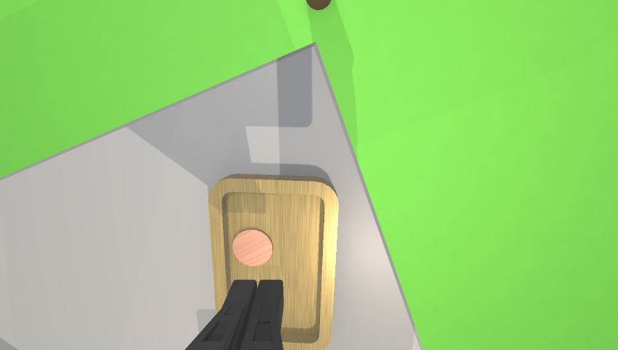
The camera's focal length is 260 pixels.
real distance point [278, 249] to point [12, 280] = 177mm.
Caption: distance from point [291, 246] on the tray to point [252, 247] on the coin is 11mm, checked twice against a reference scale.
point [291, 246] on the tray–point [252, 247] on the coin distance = 11mm.
